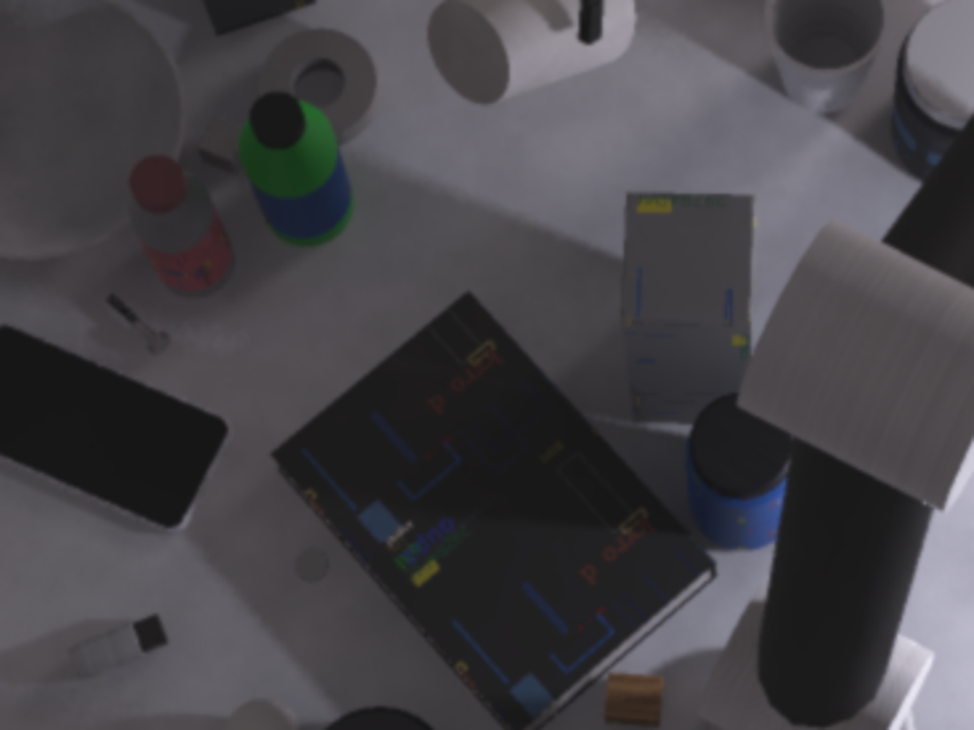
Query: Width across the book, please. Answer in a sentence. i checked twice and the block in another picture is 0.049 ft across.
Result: Edge to edge, the book spans 0.5 ft.
